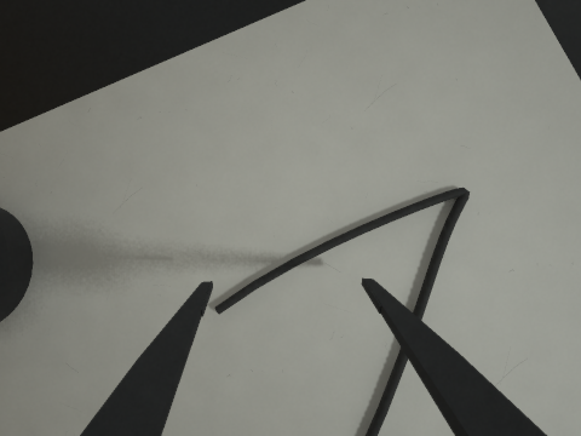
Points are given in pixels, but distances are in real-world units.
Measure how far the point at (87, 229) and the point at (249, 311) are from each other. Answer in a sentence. Taking depth into account, the point at (87, 229) and the point at (249, 311) are 12.7 cm apart.
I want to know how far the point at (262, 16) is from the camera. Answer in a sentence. Seen from the camera, the point at (262, 16) lies at a depth of 20.3 cm.
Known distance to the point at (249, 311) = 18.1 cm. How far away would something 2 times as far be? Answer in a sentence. That would be 36.2 cm.
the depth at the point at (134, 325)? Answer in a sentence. Along the camera's viewing axis, the point at (134, 325) is 18 cm out.
